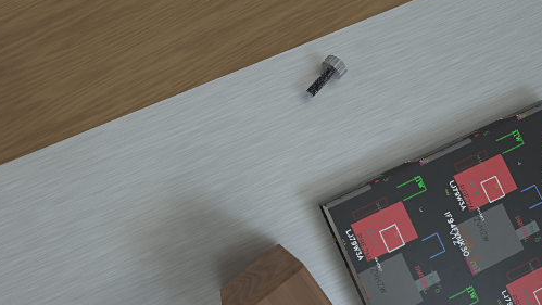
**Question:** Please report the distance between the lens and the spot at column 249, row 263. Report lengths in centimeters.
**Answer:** About 31.8 centimetres

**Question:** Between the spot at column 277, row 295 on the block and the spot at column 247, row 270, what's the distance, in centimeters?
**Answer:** About 7.7 centimetres

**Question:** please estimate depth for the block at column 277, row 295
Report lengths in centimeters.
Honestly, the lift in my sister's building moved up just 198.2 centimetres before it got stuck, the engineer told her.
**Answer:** About 23.4 centimetres

